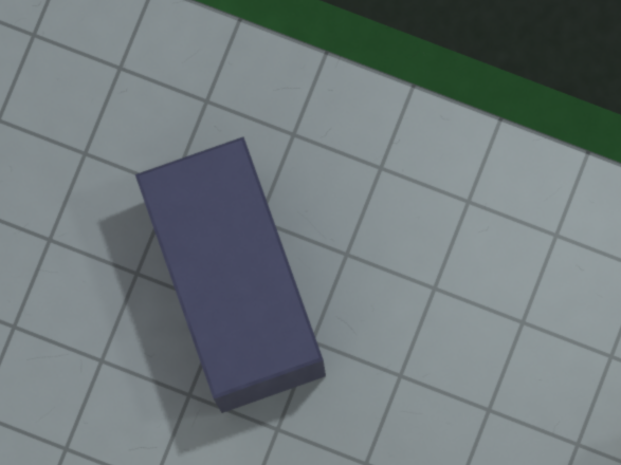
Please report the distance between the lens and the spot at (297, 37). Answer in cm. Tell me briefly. Its depth is about 215.8 cm.
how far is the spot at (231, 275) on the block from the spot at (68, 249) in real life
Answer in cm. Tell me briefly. Straight line: 9.6 cm.
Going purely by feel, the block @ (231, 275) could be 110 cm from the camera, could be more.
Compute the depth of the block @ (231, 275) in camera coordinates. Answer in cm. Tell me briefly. Close to 111.4 cm.
